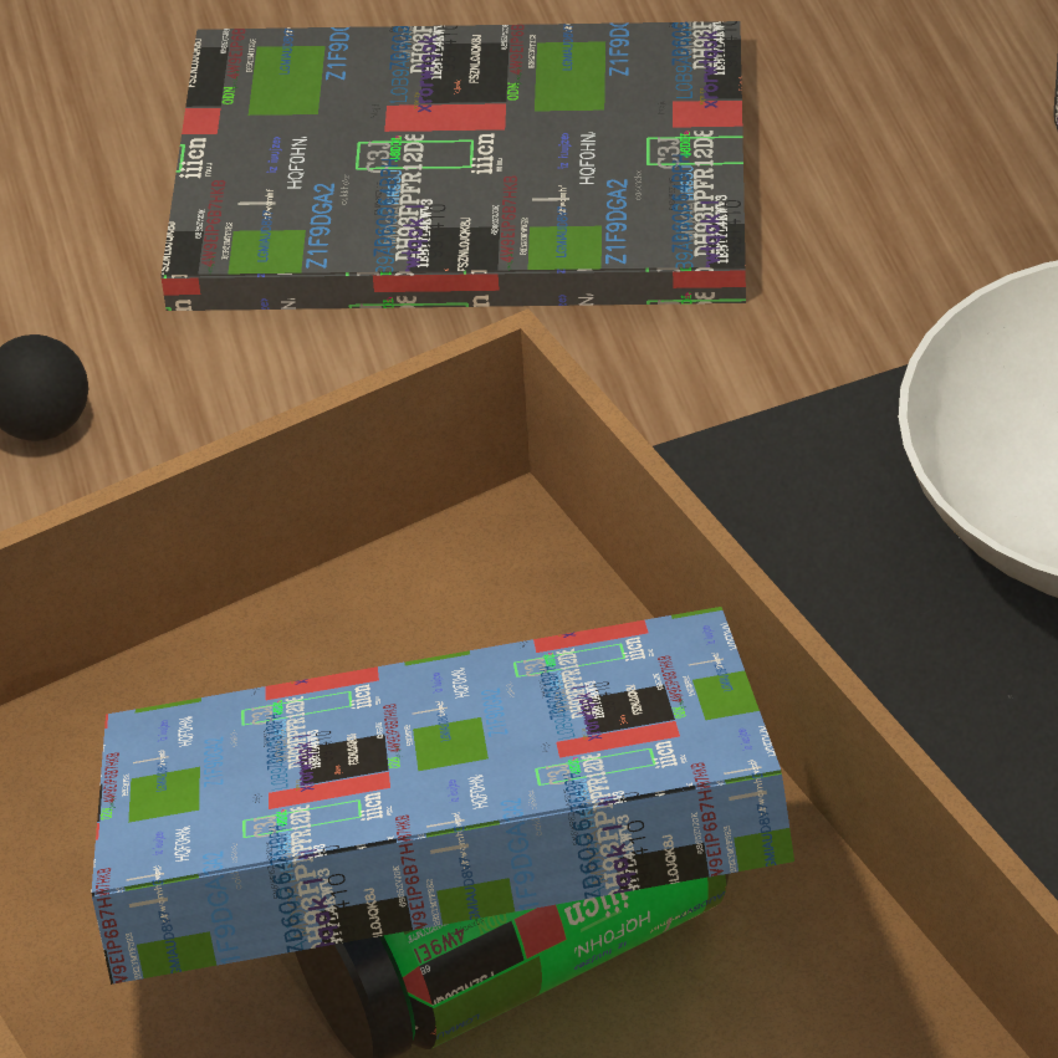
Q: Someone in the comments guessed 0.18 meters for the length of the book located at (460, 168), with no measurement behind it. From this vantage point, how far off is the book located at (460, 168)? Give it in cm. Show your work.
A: Real span ≈ 22.6 cm
Edges: (176, 170), (742, 162)
Span in pixels = sqrt((742 - 176)^2 + (170 - 162)^2) = 566 px
Focal length ≈ 3690 px
Depth = focal length * real span / span in pixels = 3690 * 22.6 / 566 = 147.3 cm
